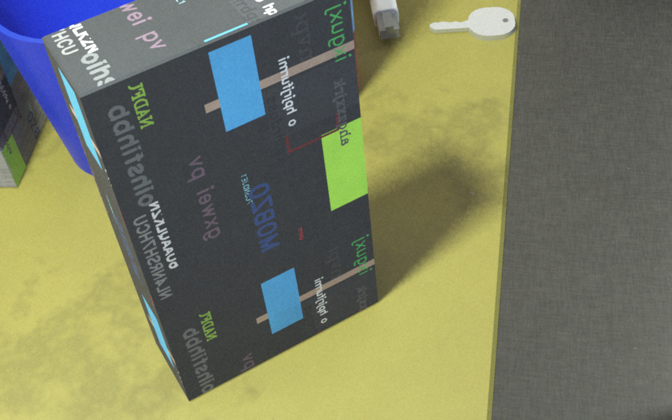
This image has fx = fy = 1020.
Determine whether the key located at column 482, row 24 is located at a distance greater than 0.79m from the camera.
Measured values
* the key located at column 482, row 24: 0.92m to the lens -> yes
